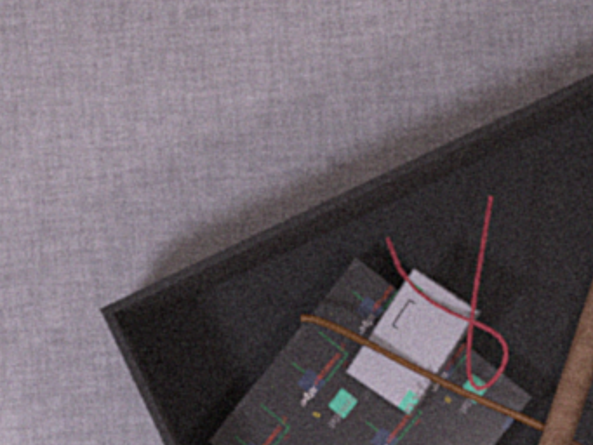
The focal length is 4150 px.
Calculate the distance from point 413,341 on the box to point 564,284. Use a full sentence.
As the crow flies, point 413,341 on the box to point 564,284 is 0.5 feet.
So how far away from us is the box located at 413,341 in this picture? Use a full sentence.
In camera coordinates, the box located at 413,341 has a depth of 11 feet.
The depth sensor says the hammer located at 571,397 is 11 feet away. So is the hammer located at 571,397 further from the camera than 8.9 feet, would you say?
yes
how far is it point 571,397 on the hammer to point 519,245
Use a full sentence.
In the real scene, point 571,397 on the hammer and point 519,245 are separated by 0.5 feet, point to point.
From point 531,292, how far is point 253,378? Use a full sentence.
In the real scene, point 531,292 and point 253,378 are separated by 0.8 feet, point to point.
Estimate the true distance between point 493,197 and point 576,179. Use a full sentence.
In the real scene, point 493,197 and point 576,179 are separated by 0.2 feet, point to point.
